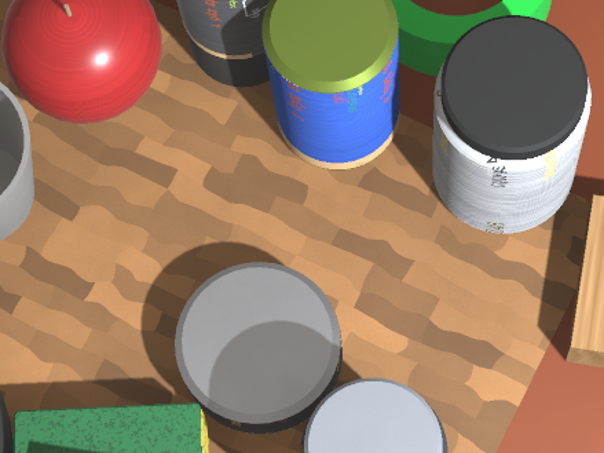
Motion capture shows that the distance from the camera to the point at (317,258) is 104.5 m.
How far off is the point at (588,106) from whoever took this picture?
94.7cm
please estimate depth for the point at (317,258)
104.5 m can't be right. It looks like about 104.5cm.
